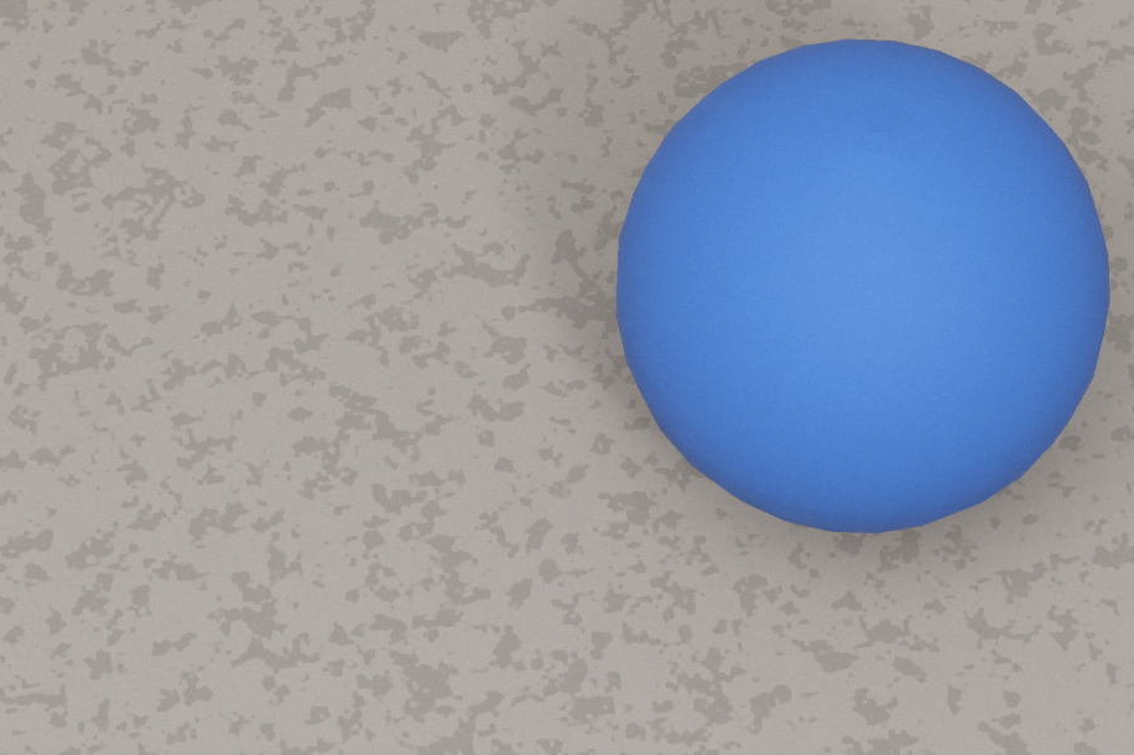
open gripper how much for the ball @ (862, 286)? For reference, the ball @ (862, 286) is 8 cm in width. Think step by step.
True span = 8.0 cm, as given
Answer: 8.0 cm
